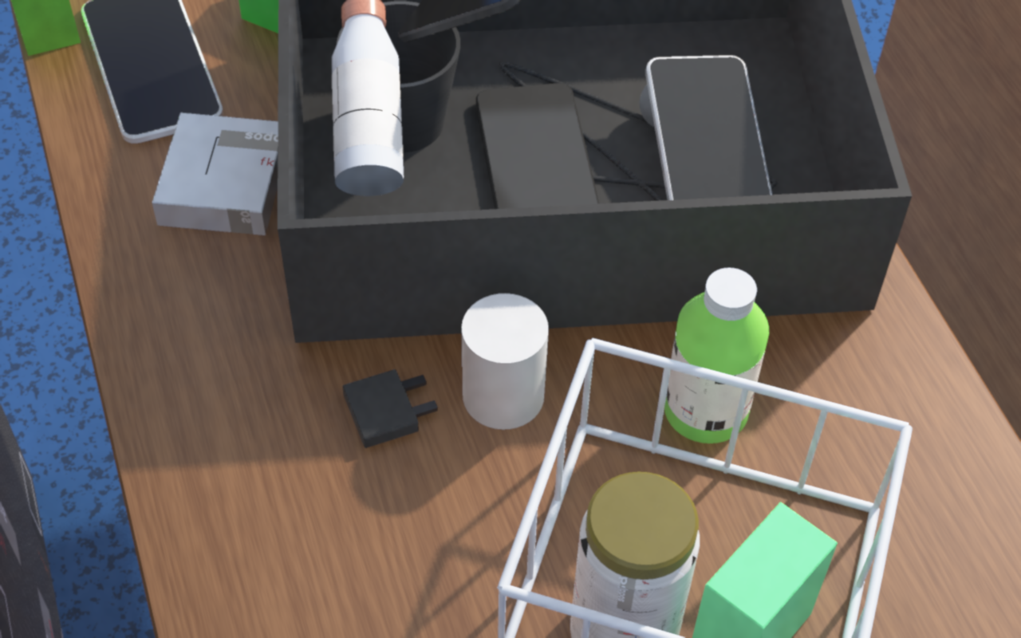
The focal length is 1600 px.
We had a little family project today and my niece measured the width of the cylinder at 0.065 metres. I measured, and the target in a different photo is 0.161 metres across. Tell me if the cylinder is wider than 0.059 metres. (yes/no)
yes
